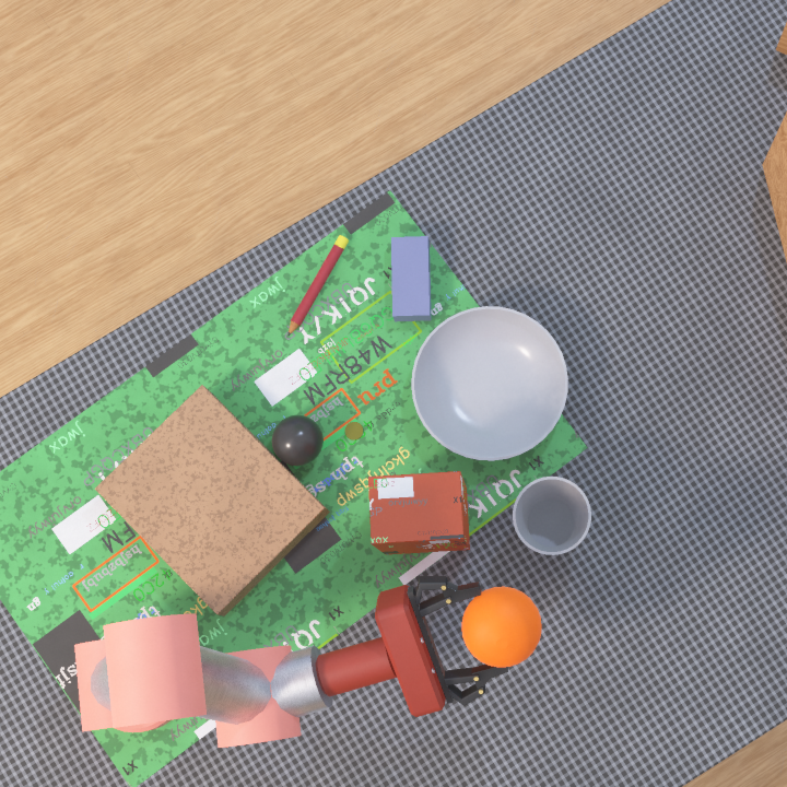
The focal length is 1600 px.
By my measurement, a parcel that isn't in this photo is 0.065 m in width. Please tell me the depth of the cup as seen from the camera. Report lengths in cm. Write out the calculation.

Real size: about 8.4 cm
Edges: (513, 515), (590, 515)
Size in pixels = 590 - 513 = 77 px
Distance = focal length * real size / size in pixels = 1600 * 8.4 / 77 = 174.5 cm
